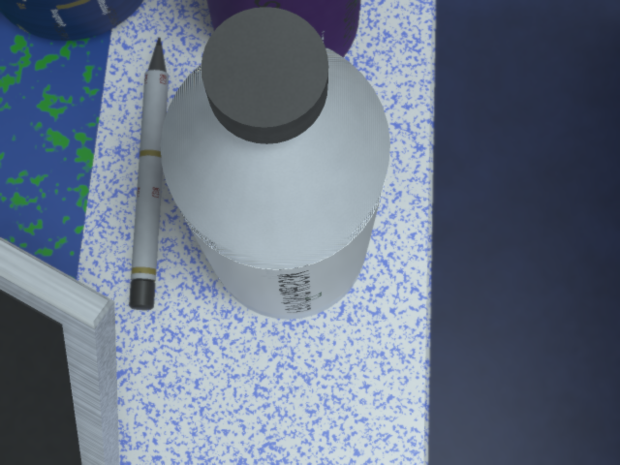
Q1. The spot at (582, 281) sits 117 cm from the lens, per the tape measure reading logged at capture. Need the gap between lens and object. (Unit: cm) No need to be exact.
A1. 117 cm

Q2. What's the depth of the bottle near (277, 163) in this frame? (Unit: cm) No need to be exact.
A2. 24 cm

